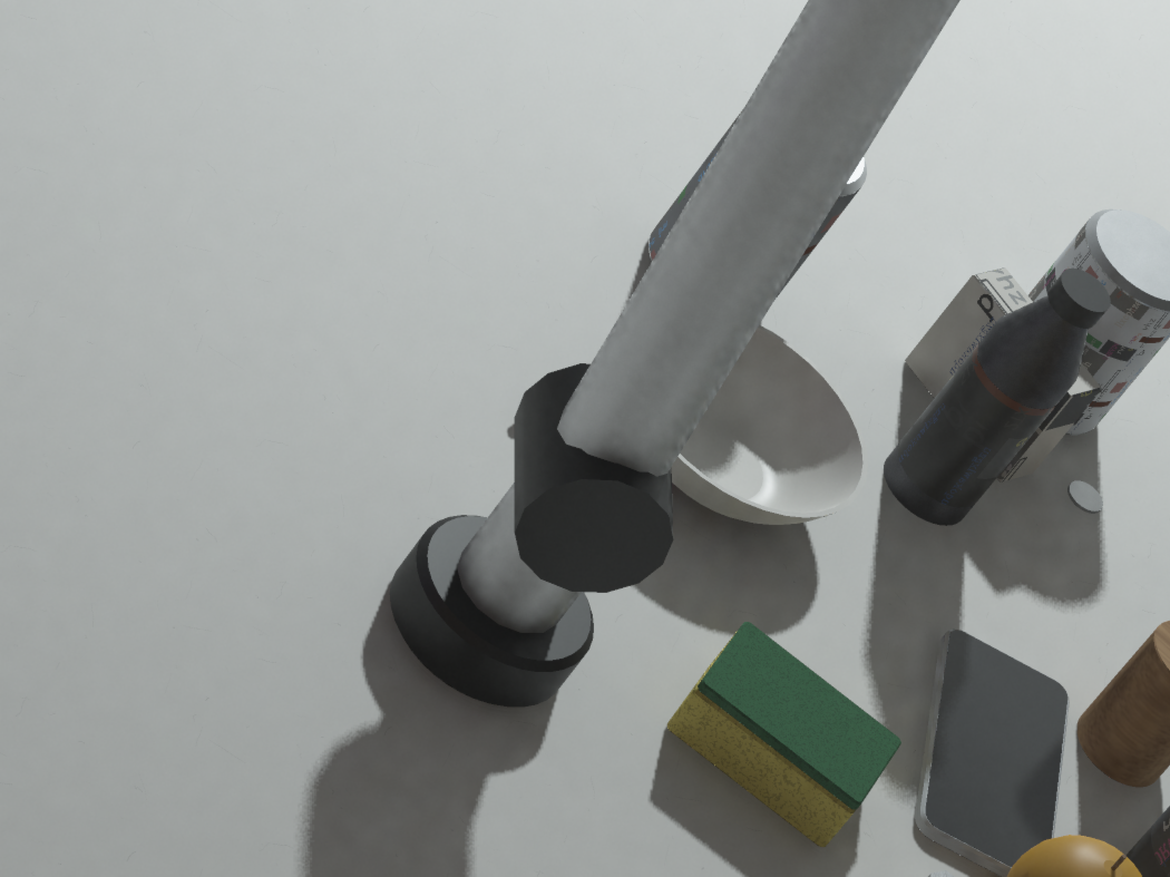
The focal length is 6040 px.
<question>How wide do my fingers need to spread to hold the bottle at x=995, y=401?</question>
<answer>0.05 meters.</answer>
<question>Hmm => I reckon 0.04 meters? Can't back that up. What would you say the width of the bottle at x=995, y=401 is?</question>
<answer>0.05 meters.</answer>
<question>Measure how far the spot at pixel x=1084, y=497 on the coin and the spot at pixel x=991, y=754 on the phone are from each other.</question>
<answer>0.25 meters.</answer>
